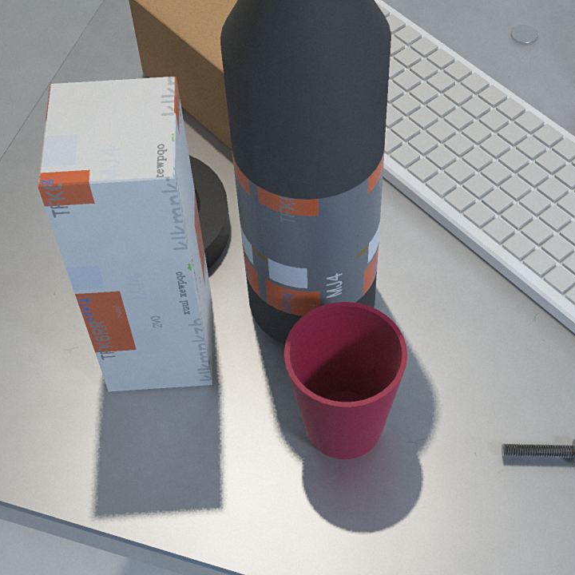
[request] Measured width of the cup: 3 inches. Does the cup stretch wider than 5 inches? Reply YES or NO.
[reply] NO.
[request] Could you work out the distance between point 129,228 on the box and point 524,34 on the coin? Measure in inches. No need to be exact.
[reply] About 21 inches.
